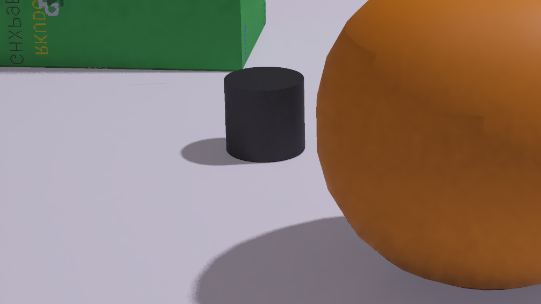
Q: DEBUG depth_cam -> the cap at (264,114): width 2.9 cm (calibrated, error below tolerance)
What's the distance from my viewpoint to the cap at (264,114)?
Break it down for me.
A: Real size ≈ 2.9 cm (given)
Edge pixels: (225, 115), (304, 113)
Size in pixels = sqrt((304 - 225)^2 + (115 - 113)^2) = 79 px
Focal length ≈ 1570 px
Distance from the camera = focal length * real size / size in pixels = 1570 * 2.9 / 79 = 57.6 cm
